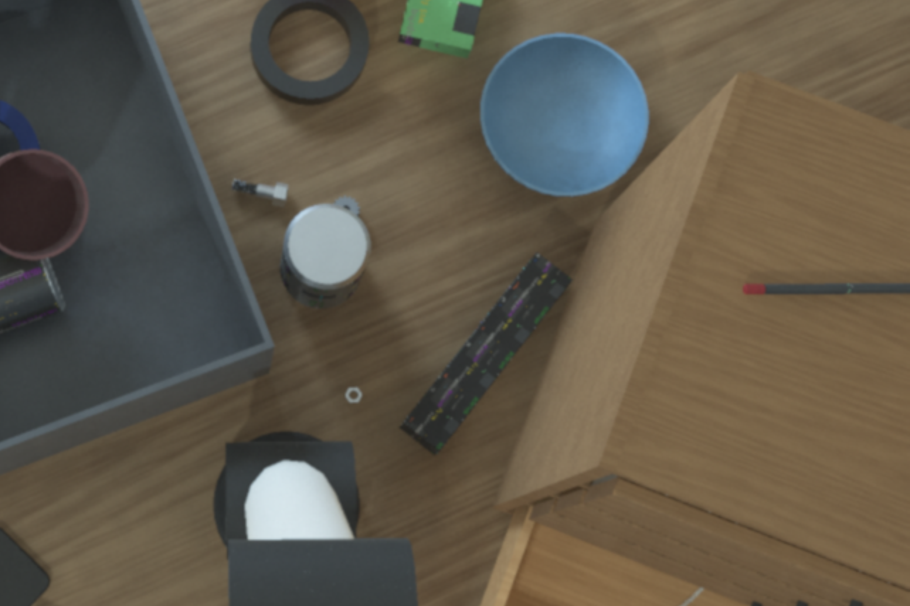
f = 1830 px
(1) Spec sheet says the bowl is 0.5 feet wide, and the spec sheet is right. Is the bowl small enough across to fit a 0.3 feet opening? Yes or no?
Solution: No
